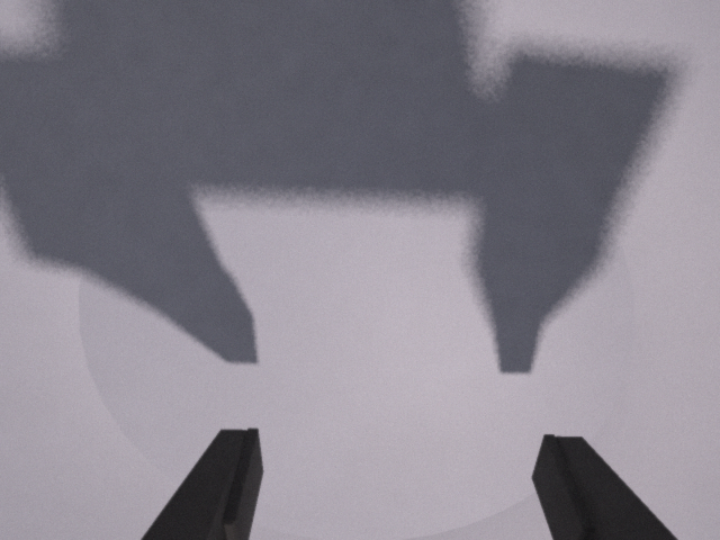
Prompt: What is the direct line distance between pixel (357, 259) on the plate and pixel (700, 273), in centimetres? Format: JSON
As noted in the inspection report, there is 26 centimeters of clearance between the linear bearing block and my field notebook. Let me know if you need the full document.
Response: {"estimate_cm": 8}

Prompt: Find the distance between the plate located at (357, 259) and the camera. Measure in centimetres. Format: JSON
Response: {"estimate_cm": 11.7}

